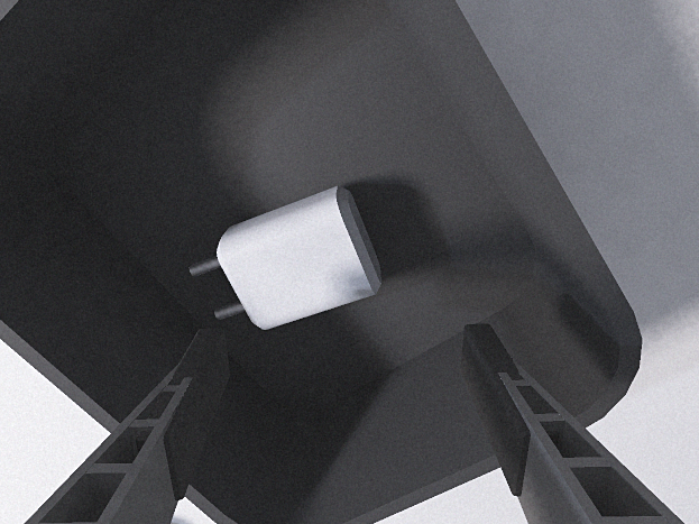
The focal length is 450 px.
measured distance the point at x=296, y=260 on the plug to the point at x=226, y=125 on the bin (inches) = 2
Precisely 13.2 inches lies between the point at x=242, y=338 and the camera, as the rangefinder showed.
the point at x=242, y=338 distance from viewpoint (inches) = 13.2
